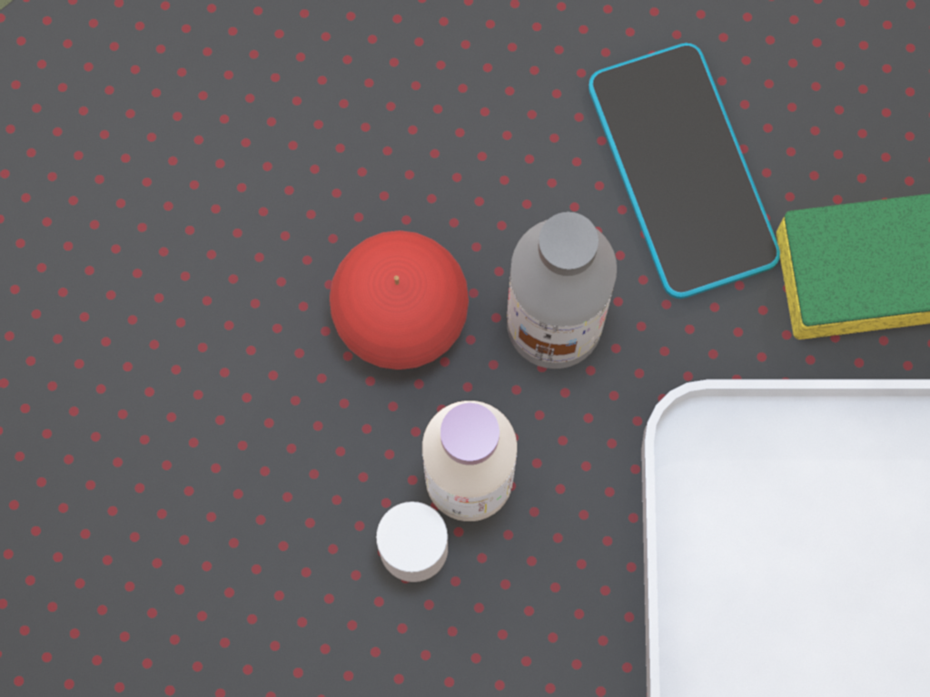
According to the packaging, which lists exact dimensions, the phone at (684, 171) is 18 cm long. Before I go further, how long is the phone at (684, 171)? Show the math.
Real span = 18.0 cm (your figure)
There's nothing to calculate: the length is 18.0 cm.
